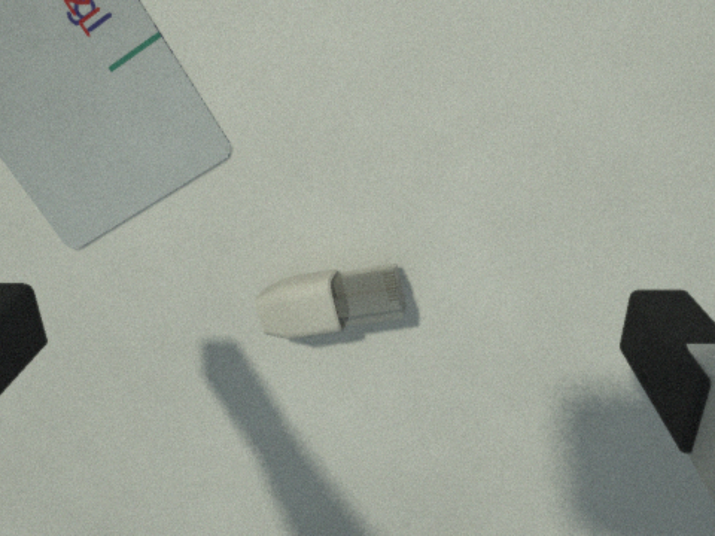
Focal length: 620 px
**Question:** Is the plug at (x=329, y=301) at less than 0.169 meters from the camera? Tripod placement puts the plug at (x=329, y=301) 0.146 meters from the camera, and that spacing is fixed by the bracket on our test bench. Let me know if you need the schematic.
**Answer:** yes

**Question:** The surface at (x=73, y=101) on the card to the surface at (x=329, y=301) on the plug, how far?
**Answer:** about 0.077 meters

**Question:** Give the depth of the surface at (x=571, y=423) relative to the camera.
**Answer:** about 0.16 meters

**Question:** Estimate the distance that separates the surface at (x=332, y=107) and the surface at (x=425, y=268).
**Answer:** about 0.044 meters

